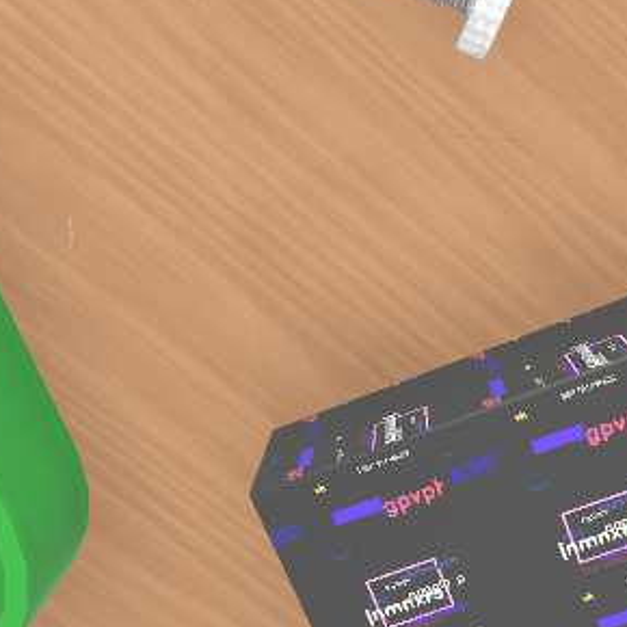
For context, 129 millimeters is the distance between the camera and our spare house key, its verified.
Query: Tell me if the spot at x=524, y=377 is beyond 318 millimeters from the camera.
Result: no
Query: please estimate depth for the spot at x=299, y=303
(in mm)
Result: 289 millimeters from the camera.
